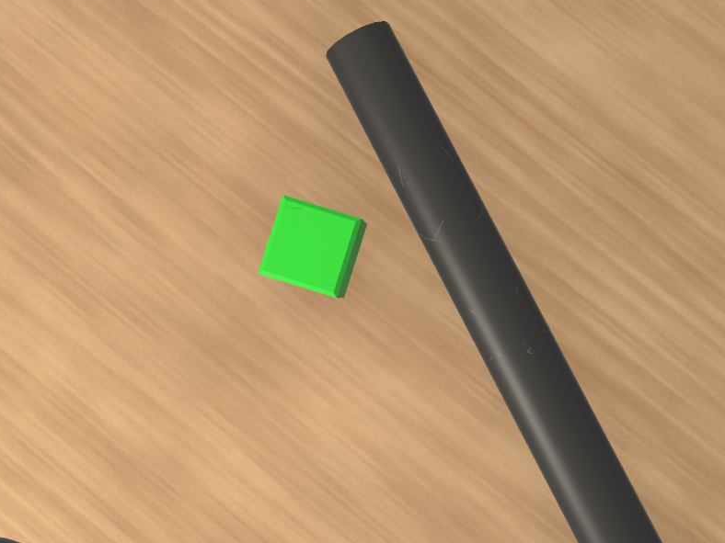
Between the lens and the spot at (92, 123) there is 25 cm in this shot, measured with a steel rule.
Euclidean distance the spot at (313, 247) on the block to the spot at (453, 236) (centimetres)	3.4
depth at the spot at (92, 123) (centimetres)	25
